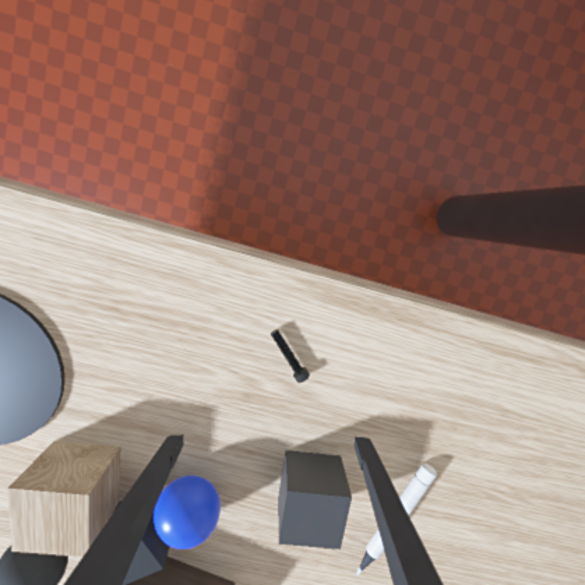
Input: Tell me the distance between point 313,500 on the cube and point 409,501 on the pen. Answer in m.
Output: Approximately 0.077 metres.
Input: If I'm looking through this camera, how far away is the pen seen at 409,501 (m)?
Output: I'd say 0.238 metres.
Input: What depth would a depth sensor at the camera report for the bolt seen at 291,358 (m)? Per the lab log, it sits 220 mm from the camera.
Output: That's 0.22 metres.
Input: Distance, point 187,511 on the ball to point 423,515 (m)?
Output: It comes to 0.166 metres.
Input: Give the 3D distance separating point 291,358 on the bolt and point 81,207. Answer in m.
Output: I get 0.146 metres.
